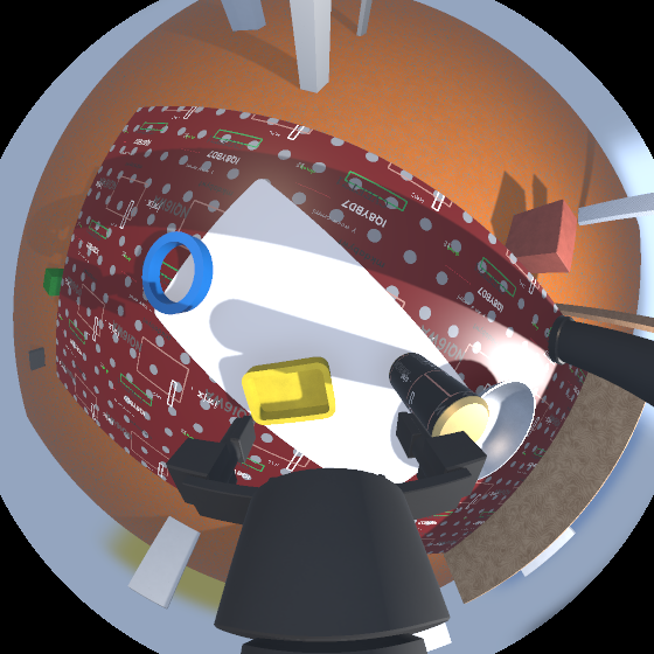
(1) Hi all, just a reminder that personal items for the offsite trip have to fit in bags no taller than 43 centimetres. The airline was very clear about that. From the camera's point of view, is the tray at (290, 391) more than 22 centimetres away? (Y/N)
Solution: Y
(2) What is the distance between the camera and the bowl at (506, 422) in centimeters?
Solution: 28 centimetres from the camera.
